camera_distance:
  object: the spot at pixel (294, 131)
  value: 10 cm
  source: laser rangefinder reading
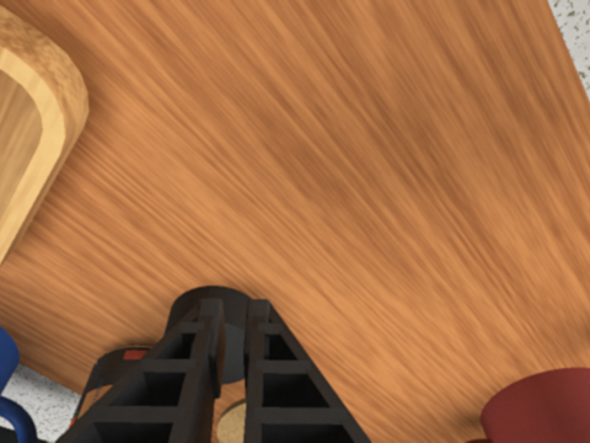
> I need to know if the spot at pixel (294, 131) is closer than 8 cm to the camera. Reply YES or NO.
NO
